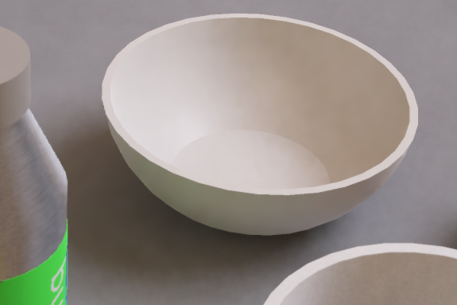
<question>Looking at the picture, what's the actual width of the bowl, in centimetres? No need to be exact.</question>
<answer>11</answer>
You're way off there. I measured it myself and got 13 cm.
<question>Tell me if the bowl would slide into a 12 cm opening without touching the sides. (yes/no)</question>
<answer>No</answer>
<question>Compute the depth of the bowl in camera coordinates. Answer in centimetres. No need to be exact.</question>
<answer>62</answer>
